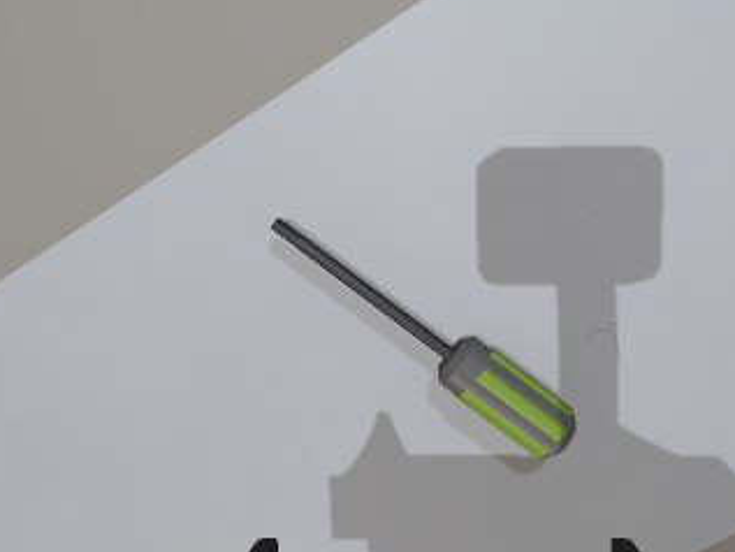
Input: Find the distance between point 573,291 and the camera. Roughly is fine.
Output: 25 cm
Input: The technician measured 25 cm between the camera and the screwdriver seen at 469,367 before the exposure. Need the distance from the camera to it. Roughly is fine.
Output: 25 cm
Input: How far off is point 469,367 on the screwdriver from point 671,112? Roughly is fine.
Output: 11 cm
